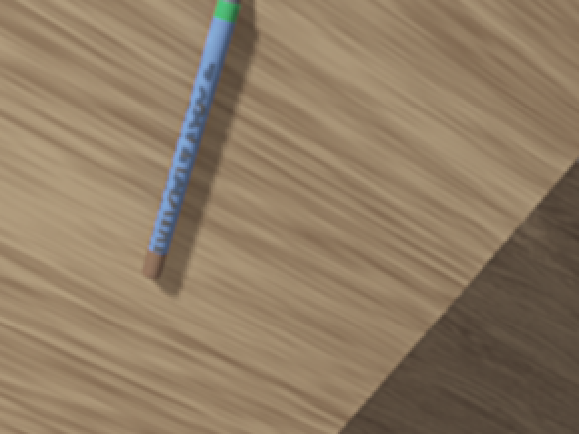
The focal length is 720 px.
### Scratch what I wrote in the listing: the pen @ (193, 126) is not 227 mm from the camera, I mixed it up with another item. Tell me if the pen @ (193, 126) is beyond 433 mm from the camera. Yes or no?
no

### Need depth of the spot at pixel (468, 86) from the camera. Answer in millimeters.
The spot at pixel (468, 86) sits about 310 mm away.

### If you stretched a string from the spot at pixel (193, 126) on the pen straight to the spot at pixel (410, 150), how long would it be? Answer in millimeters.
About 94 mm, straight-line.

